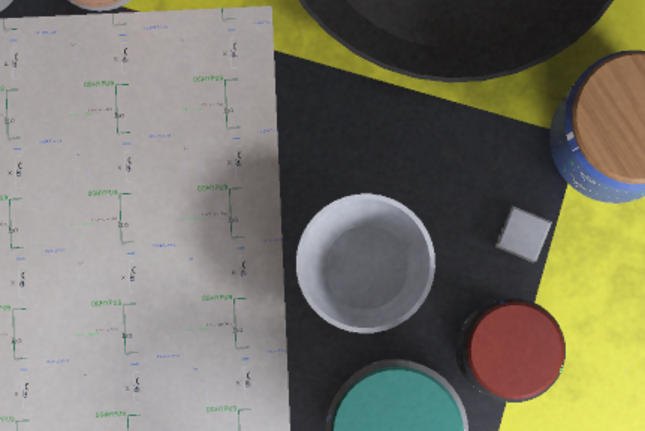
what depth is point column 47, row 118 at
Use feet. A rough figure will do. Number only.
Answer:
5
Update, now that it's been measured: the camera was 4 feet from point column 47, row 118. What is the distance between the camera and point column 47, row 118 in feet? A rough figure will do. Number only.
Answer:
4
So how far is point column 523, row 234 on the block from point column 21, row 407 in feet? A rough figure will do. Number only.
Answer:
1
